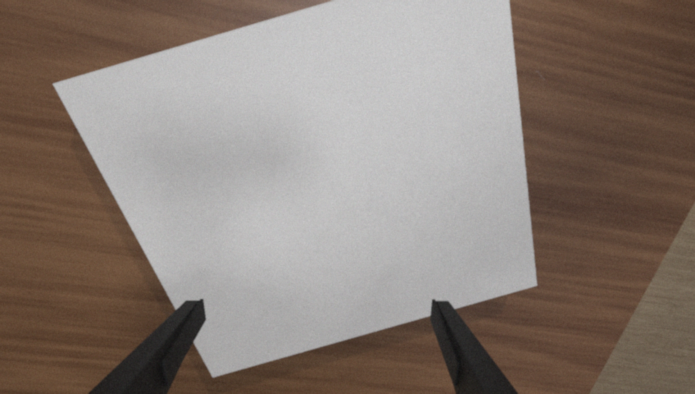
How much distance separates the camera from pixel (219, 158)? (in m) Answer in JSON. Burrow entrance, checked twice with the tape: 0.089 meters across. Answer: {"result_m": 0.193}
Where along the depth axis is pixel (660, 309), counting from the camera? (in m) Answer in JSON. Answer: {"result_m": 1.117}
